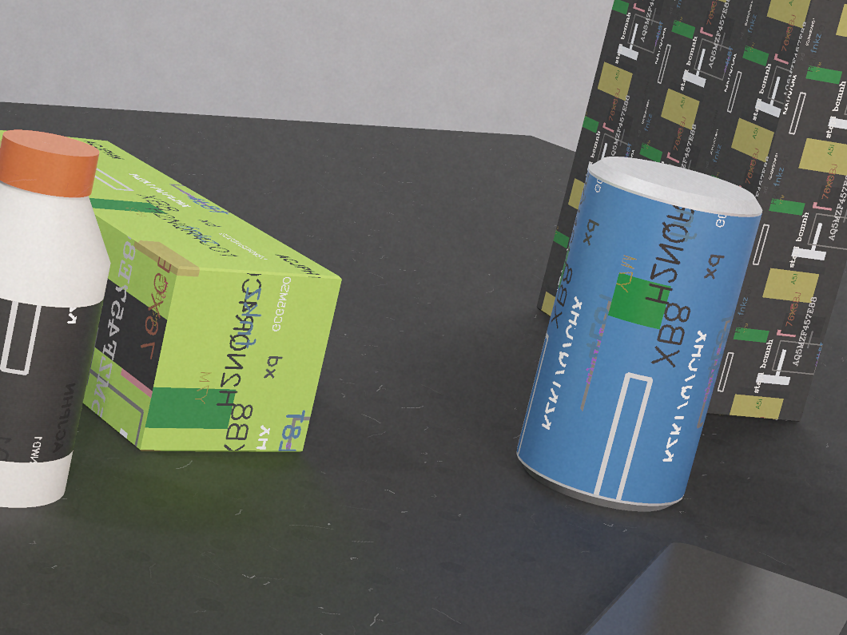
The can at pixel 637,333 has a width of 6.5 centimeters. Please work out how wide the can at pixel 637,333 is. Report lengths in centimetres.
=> 6.5 centimeters
